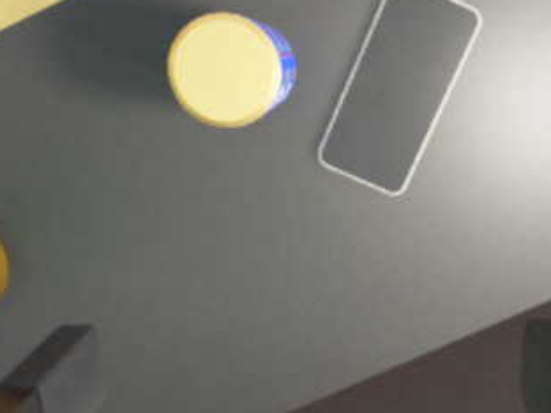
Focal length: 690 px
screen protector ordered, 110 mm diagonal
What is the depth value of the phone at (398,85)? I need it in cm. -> 51.8
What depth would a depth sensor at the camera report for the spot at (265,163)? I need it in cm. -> 55.1
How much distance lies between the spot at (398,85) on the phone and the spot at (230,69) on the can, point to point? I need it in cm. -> 15.6
